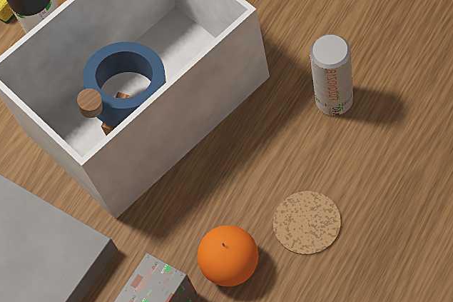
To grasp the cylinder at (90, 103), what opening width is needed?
I'd estimate 0.1ft.
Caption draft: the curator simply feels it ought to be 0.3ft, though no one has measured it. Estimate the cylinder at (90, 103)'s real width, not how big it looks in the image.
Maybe 0.1ft.
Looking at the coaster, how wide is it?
It's about 0.3ft across.
